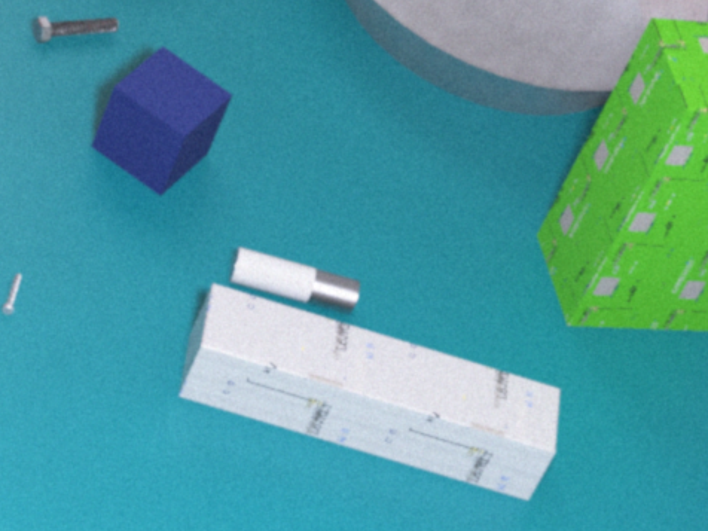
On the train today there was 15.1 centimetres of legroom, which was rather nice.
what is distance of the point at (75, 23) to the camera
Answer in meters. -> That's 1.88 m.
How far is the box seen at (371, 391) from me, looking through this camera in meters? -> The depth is 1.73 m.
